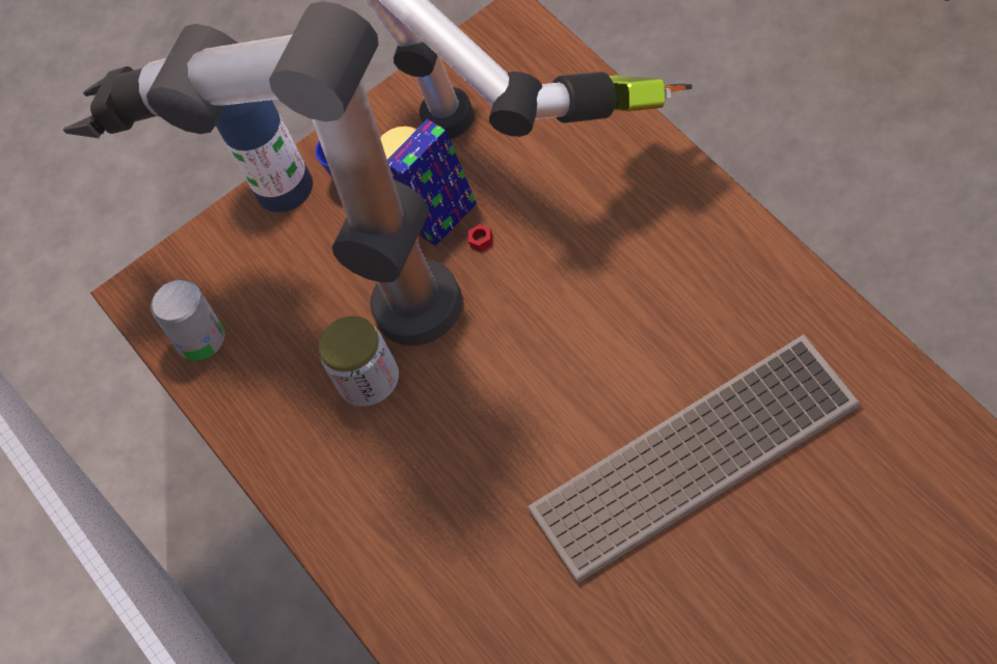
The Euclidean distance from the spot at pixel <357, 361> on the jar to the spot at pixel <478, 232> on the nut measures 31 centimeters.
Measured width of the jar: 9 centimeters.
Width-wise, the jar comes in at 9 centimeters.
